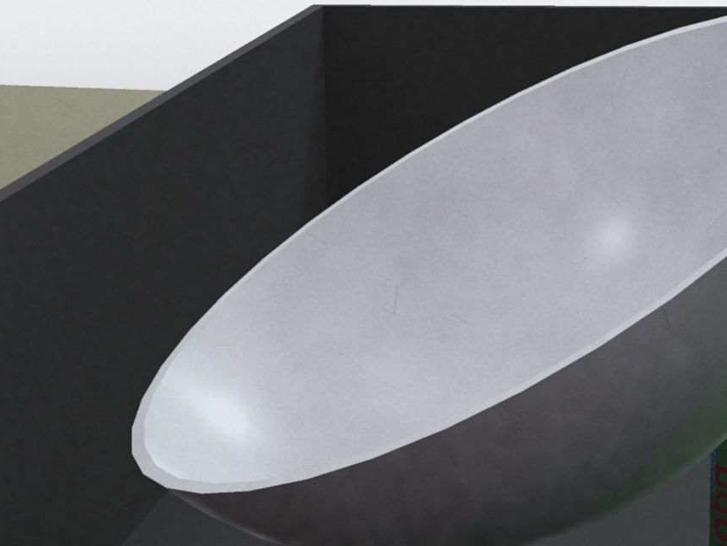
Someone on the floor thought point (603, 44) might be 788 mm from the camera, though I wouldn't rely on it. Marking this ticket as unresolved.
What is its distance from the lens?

Approx. 887 mm.

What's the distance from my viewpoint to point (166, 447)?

Approx. 488 mm.

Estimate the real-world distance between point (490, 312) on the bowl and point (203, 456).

Approx. 86 mm.

